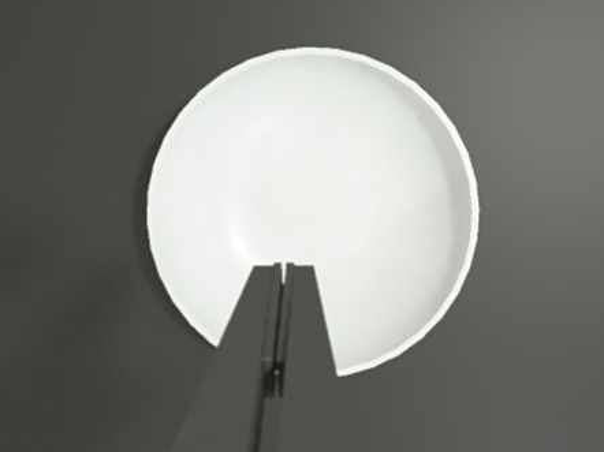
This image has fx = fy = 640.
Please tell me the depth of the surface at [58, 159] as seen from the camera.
I'd estimate 14.4 in.
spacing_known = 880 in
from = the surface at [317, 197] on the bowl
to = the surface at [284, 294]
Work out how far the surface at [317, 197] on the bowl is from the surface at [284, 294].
880 in can't be right. It looks like about 9.1 in.
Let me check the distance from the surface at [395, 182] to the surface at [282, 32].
That's roughly 4.1 in.
